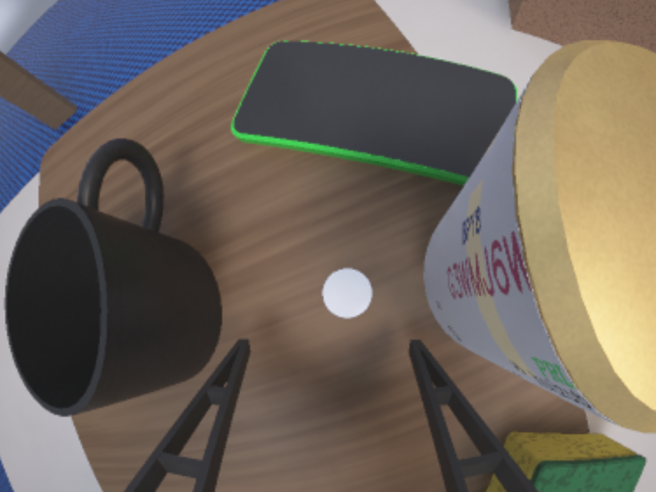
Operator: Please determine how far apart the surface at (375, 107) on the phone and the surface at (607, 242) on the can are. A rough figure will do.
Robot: Approx. 0.14 metres
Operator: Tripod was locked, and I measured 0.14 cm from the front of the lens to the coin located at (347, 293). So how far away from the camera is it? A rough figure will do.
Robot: I think there's been a mix-up: it looks like 0.14 metres, not 0.14 cm.
